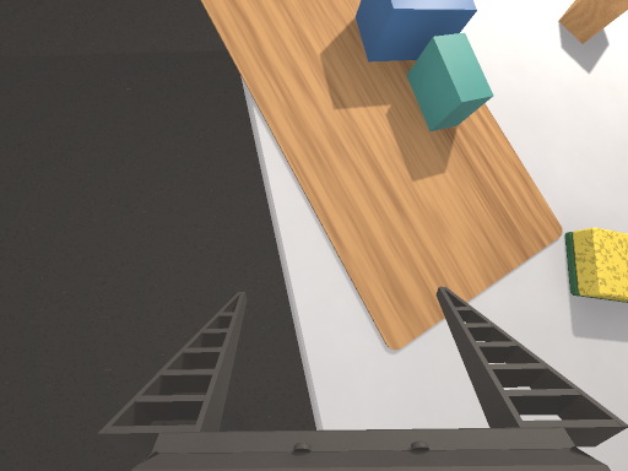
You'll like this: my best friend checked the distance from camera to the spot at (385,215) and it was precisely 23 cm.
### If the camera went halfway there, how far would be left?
11.5 cm

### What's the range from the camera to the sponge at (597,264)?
about 23.7 cm

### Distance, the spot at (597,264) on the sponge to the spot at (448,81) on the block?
about 20.5 cm

